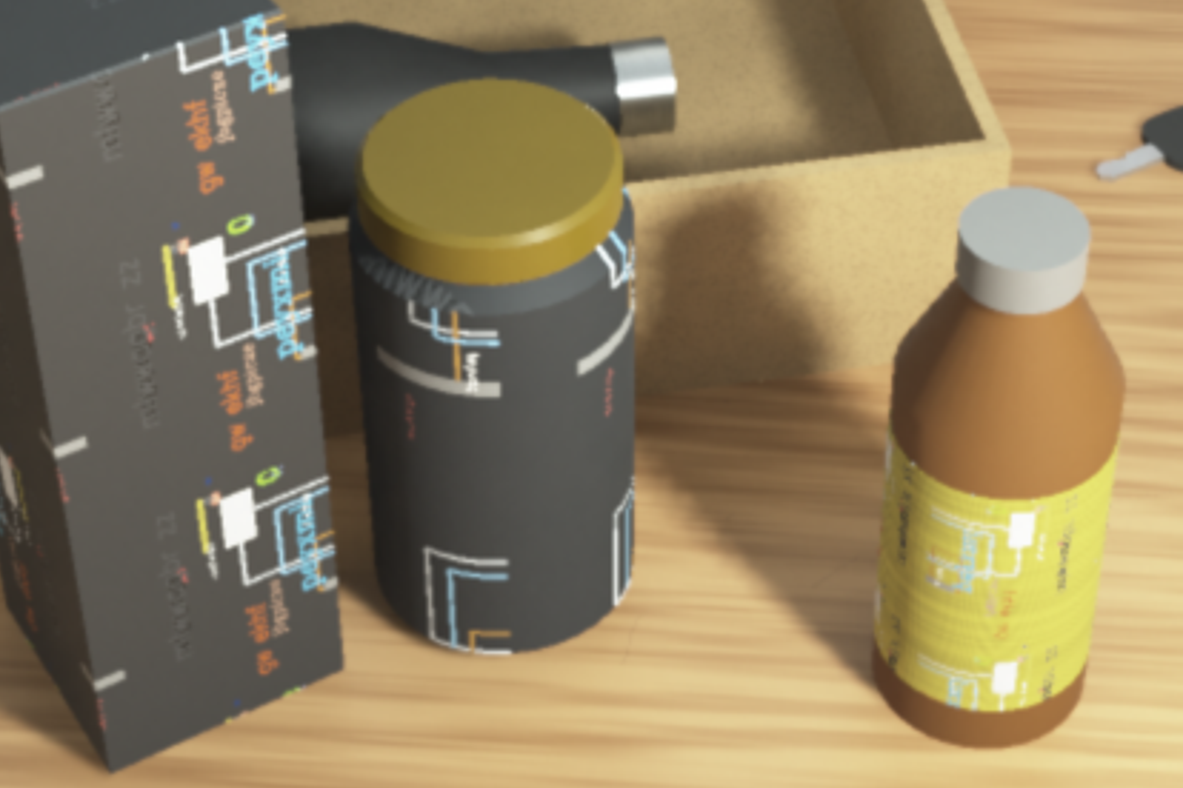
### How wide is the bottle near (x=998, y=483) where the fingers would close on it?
53 millimetres

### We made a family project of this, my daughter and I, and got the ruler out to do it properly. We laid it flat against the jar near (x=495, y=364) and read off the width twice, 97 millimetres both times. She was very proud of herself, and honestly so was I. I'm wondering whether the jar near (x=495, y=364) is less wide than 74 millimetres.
No

